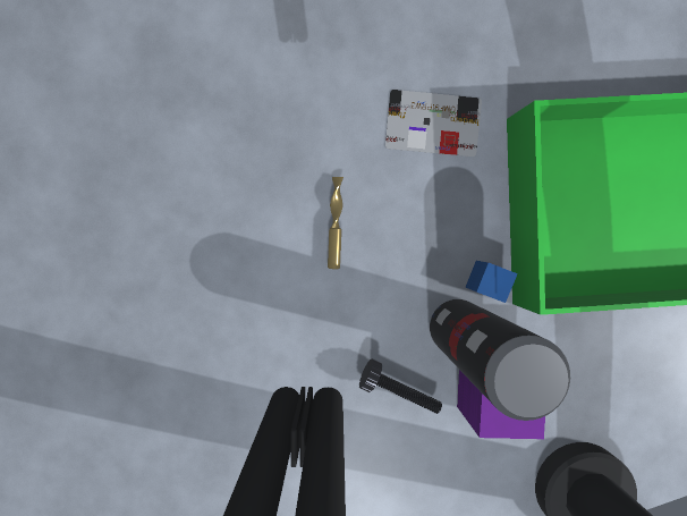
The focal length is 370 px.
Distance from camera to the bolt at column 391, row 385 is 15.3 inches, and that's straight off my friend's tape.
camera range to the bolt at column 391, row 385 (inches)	15.3
